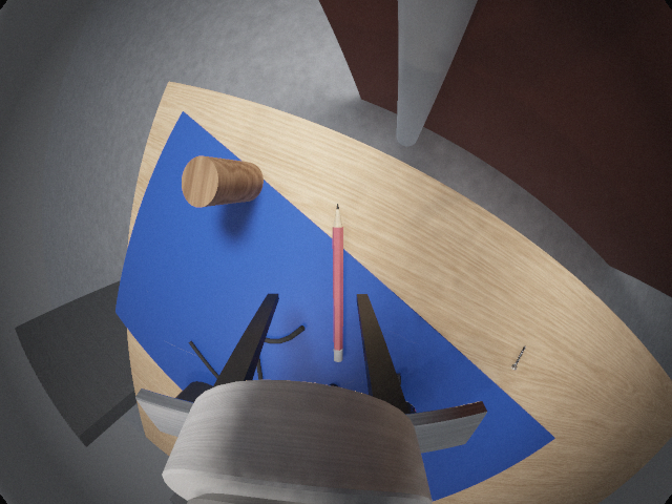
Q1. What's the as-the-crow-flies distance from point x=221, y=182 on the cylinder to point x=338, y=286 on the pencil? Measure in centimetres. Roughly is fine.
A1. About 12 cm

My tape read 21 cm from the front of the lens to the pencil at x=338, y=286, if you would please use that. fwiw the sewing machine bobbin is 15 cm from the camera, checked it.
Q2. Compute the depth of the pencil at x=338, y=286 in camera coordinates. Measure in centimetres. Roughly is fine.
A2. 21 cm

